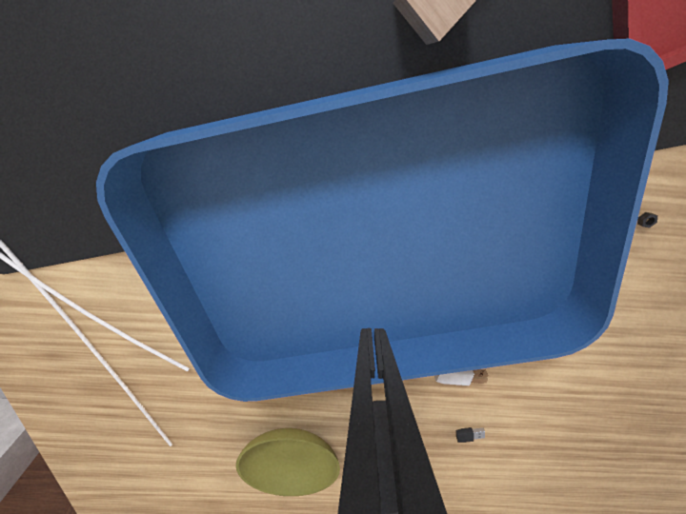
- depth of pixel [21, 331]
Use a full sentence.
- The z-distance from the camera to pixel [21, 331] is 28.8 cm.
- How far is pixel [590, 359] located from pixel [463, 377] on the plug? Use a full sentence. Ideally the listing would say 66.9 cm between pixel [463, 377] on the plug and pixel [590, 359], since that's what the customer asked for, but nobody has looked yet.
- The direct distance between pixel [463, 377] on the plug and pixel [590, 359] works out to 12.1 cm.
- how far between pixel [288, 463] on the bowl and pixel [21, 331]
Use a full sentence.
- A string stretched from pixel [288, 463] on the bowl to pixel [21, 331] would measure 28.9 cm.
